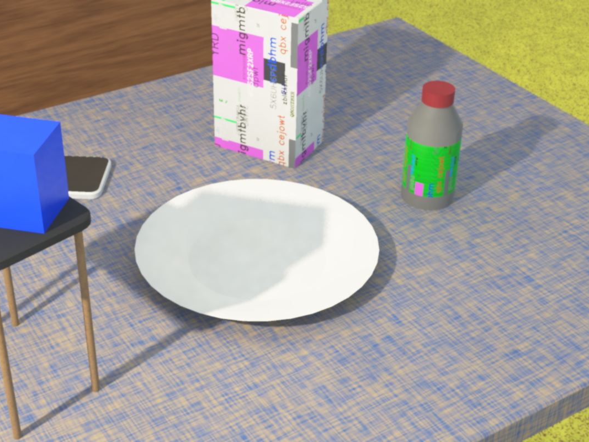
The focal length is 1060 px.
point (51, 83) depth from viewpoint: 1.51 meters
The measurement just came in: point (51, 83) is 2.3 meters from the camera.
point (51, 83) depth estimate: 2.3 meters
